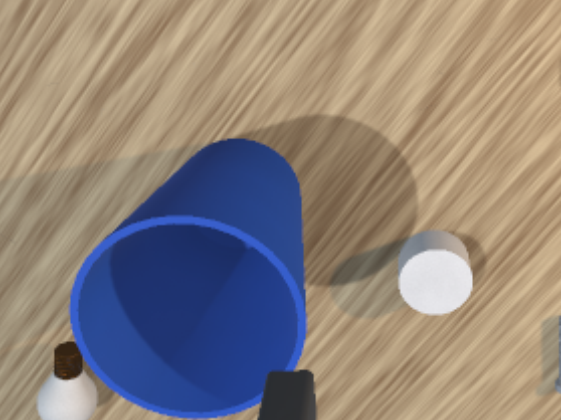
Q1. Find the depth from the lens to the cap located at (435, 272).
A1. 15.6 inches.

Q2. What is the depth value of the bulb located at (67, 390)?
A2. 17.5 inches.

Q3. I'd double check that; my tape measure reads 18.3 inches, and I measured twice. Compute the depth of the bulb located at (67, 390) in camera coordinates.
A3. 18.3 inches.

